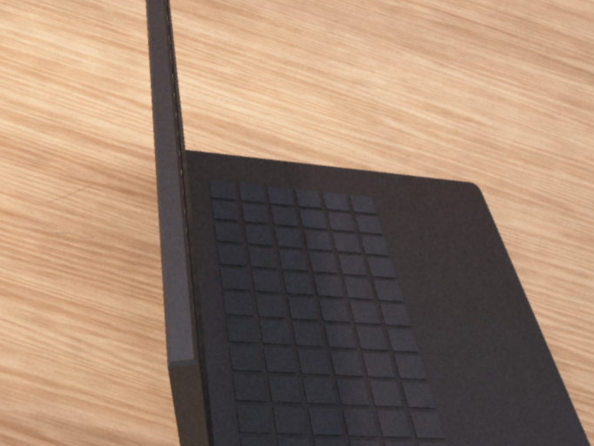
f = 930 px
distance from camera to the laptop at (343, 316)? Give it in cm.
53.4 cm
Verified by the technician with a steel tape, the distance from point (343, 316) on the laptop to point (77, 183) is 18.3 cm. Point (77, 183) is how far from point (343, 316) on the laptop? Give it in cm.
18.3 cm
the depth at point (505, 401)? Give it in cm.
51.6 cm
